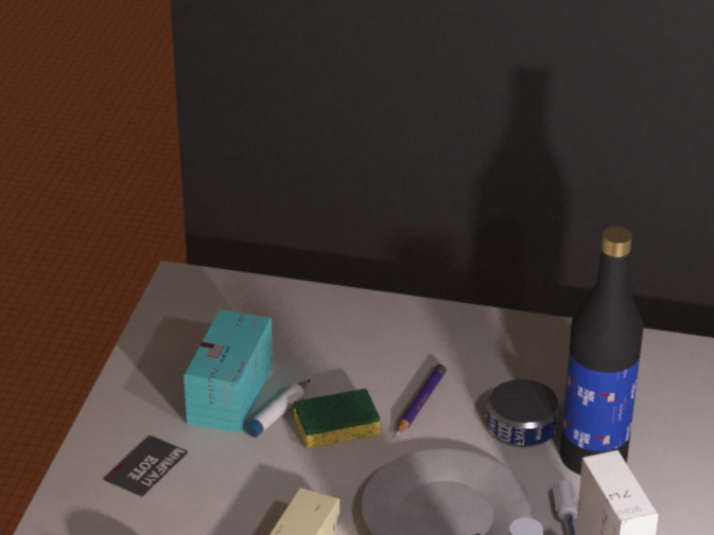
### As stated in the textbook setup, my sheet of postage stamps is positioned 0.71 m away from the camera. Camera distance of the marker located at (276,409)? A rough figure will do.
2.1 m

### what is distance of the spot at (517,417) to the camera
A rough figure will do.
2 m

